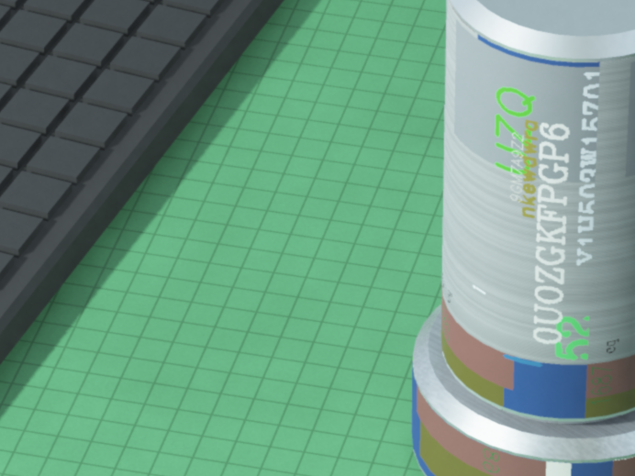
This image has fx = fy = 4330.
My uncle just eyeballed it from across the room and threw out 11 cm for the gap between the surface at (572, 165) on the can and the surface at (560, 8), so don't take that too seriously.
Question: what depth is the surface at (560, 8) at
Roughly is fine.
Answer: Approx. 107 cm

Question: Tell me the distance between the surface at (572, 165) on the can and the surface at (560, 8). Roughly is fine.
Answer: Approx. 4 cm

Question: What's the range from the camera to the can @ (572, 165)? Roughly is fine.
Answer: Approx. 108 cm

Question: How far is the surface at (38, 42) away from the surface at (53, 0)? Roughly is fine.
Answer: Approx. 2 cm

